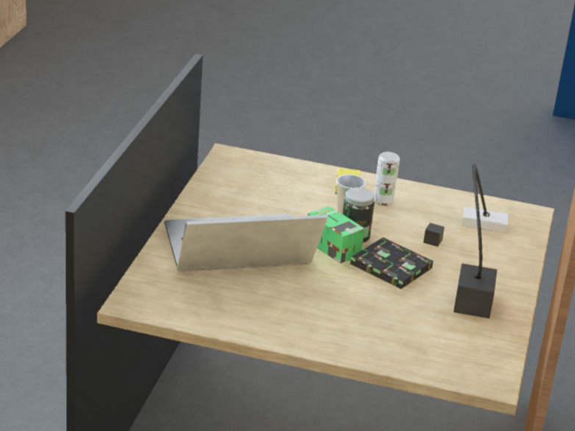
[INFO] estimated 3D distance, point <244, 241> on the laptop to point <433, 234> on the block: 1.7 feet
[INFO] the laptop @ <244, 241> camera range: 10.2 feet
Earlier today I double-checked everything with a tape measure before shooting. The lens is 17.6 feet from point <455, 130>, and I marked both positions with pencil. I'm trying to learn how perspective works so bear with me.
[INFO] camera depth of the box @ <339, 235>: 10.6 feet
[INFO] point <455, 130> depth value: 17.6 feet
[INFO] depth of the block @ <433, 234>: 11 feet
